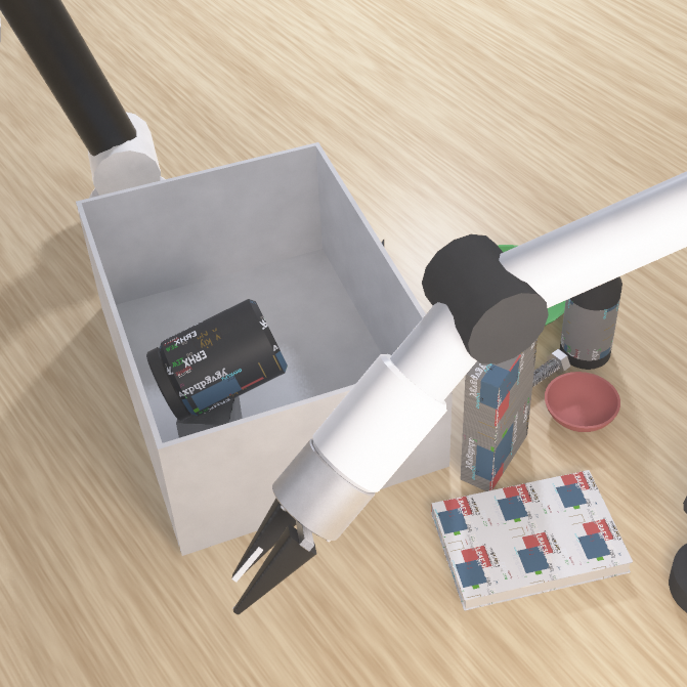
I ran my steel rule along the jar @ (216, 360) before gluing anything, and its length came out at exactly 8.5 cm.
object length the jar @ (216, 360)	8.5 cm.
